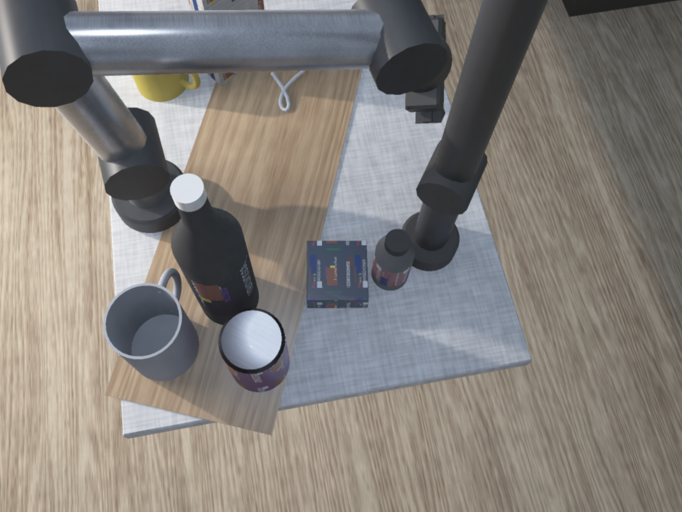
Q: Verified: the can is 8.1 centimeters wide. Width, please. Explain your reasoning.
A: Physical span = 8.1 cm (given)
There's nothing to calculate: the width is 8.1 cm.
